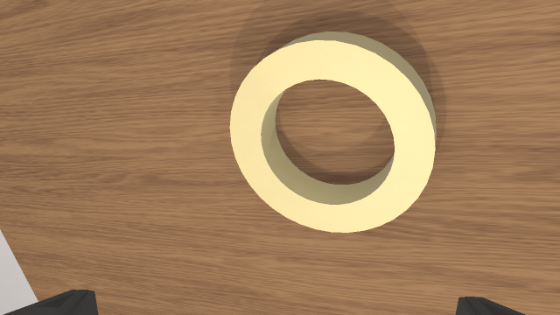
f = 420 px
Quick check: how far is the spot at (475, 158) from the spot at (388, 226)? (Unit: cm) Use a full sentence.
From the spot at (475, 158) to the spot at (388, 226) it is 6.9cm.

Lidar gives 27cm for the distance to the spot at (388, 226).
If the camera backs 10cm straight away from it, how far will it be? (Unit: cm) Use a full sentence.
Going by the figure you gave, it's 37cm.

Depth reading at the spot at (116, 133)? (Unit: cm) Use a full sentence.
Along the camera's viewing axis, the spot at (116, 133) is 31.6cm out.

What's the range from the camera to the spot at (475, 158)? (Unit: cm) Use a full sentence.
The z-distance from the camera to the spot at (475, 158) is 23.2cm.

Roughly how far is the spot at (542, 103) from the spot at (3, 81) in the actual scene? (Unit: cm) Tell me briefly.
Straight-line distance, the spot at (542, 103) to the spot at (3, 81): 37.5cm.

